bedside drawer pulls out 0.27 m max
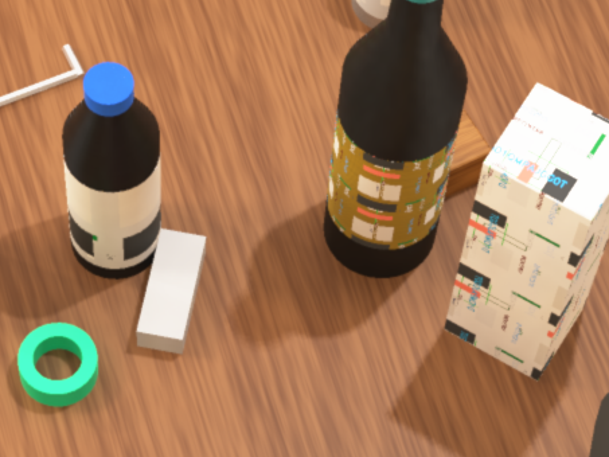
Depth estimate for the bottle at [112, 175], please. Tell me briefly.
Approximately 1.37 m.
